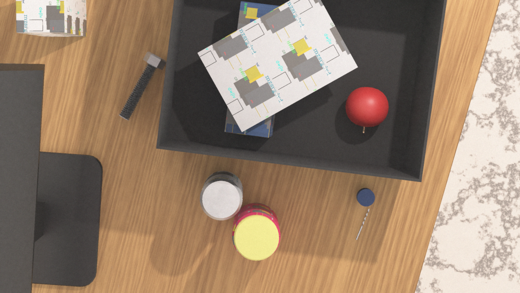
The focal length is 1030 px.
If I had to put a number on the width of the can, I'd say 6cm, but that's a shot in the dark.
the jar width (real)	7cm.
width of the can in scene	7cm.
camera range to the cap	170cm.
